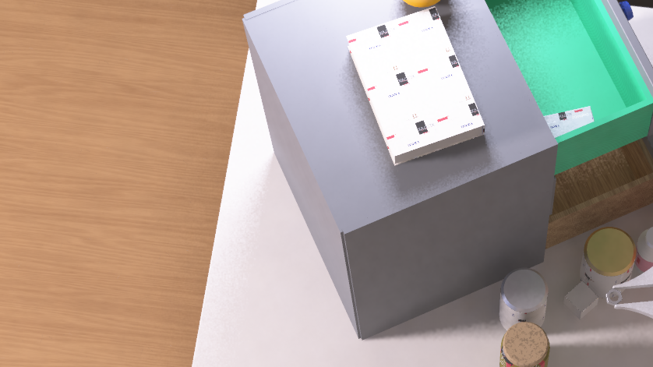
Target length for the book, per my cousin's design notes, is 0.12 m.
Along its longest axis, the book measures 0.18 m.
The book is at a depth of 2.41 m.
